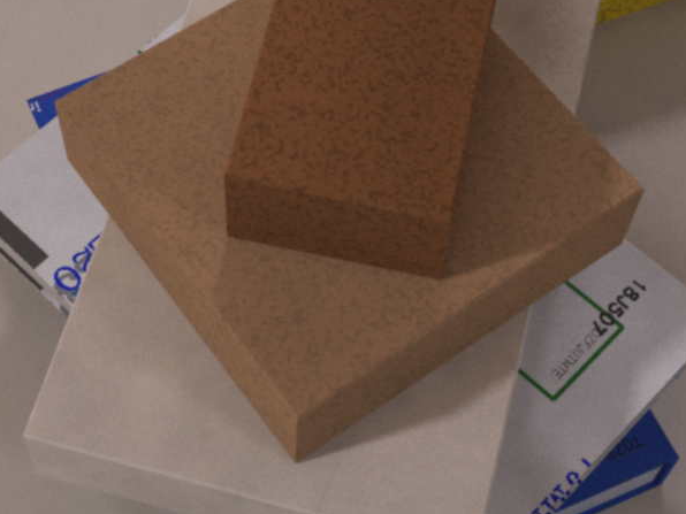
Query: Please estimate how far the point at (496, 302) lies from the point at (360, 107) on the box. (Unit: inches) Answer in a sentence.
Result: The vector from the point at (360, 107) on the box to the point at (496, 302) has a length of 2.6 inches.
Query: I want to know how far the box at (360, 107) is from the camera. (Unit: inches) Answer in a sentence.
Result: The distance from the camera to the box at (360, 107) is 15.1 inches.
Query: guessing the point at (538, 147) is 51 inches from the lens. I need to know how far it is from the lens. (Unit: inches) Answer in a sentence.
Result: The range from the camera to the point at (538, 147) is 16.5 inches.
